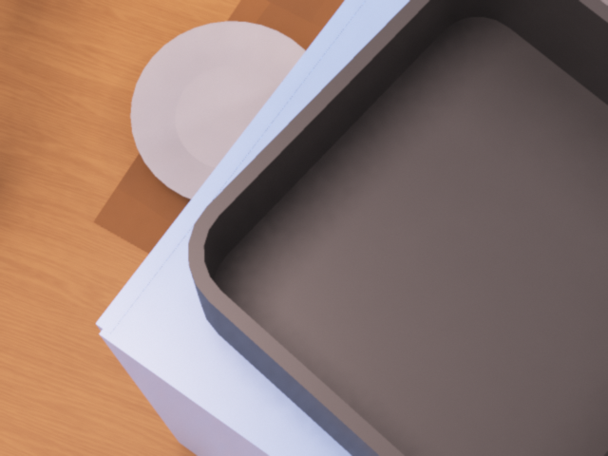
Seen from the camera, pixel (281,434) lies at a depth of 0.629 metres.
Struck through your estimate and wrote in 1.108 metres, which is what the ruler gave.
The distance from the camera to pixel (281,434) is 1.108 metres.
